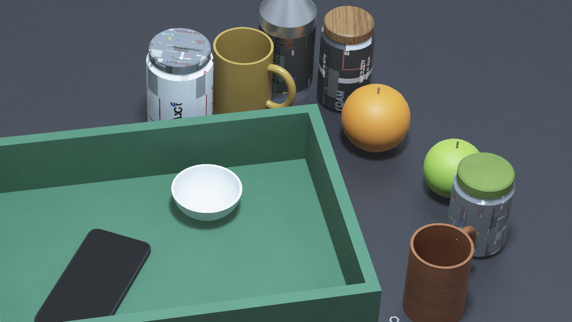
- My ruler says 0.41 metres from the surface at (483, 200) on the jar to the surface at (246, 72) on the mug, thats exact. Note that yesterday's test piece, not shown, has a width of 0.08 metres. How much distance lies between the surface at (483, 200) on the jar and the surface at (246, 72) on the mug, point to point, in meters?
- 0.41 metres, going by the figure you gave.
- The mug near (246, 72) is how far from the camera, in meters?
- The depth is 2.35 metres.
